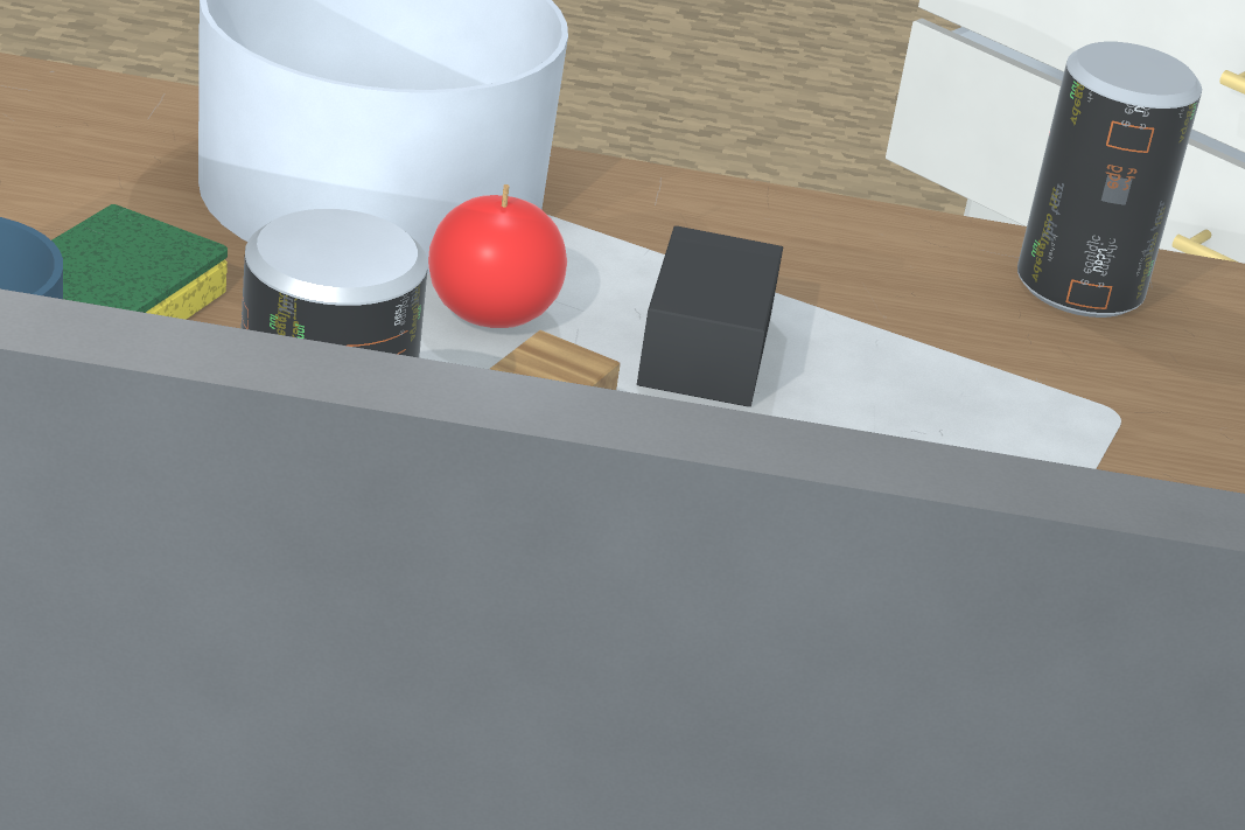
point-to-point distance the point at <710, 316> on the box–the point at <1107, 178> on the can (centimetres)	22
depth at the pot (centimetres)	122.2
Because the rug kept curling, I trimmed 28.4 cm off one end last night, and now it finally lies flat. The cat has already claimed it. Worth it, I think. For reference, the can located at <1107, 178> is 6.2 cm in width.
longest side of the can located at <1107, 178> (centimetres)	12.8
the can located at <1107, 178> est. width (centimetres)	6.2
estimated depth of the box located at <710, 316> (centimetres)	100.1
